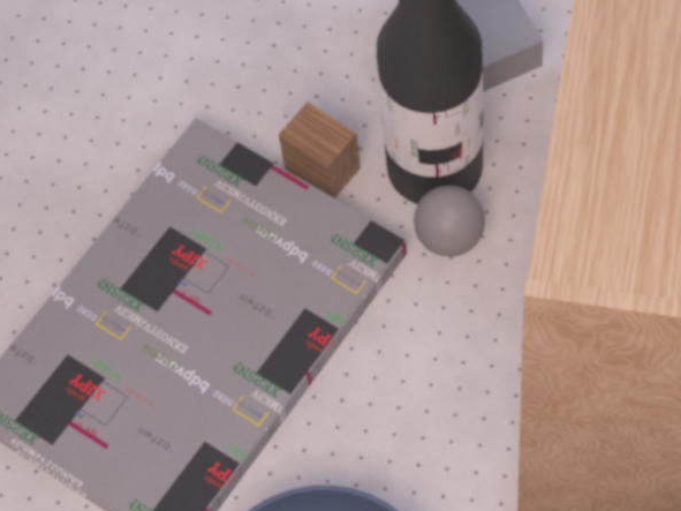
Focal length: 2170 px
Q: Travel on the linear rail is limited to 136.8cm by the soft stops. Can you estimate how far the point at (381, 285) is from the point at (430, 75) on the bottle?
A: ~16.1cm
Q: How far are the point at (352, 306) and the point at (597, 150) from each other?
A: My estimate is 33.2cm.
